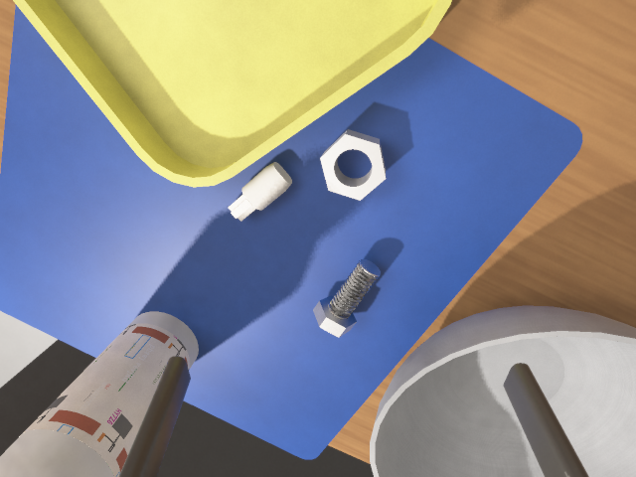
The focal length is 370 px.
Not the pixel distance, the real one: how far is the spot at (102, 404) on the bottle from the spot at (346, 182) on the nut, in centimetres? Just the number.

18.8

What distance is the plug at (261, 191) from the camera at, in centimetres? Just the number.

22.1

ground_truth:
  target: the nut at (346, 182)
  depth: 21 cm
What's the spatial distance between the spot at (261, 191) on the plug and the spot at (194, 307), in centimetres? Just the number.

11.6

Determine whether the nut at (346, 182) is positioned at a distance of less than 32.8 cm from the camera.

yes

